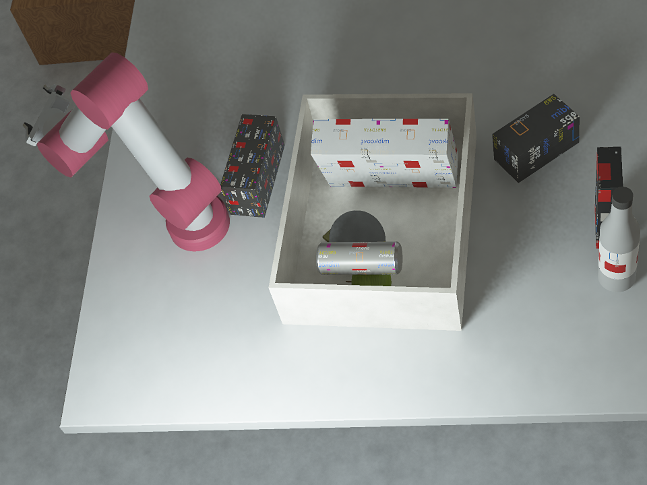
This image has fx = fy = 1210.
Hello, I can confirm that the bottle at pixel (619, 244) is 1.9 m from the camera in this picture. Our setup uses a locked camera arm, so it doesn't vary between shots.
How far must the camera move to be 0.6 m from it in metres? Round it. 1.3 m
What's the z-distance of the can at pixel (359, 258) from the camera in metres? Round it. 2 m
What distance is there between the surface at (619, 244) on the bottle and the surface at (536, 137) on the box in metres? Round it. 0.3 m
